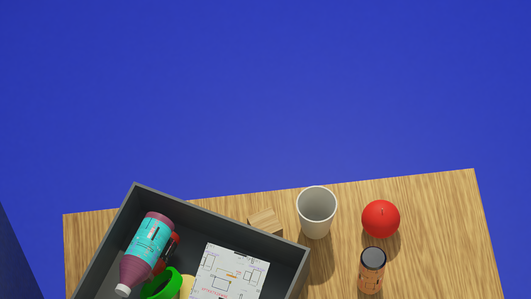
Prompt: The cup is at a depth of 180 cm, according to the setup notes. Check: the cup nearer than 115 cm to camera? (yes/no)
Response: No.

